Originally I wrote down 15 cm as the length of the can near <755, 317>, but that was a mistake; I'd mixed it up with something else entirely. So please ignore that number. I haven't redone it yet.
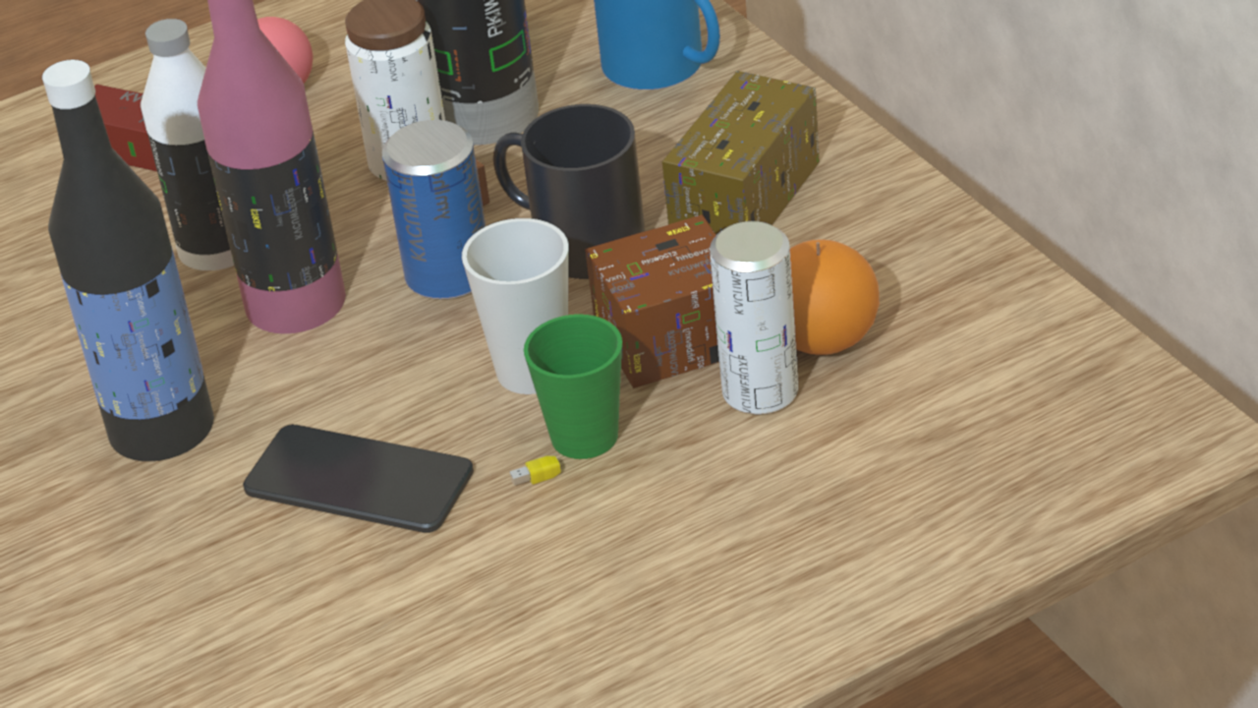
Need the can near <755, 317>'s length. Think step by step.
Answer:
Distance ≈ 179.2 cm
Opposite edges: (748, 221), (760, 414)
Apparent size = sqrt((760 - 748)^2 + (414 - 221)^2) = 193 px
Focal length ≈ 2640 px
Actual size = distance * apparent size / focal length = 179.2 * 193 / 2640 = 13.1 cm
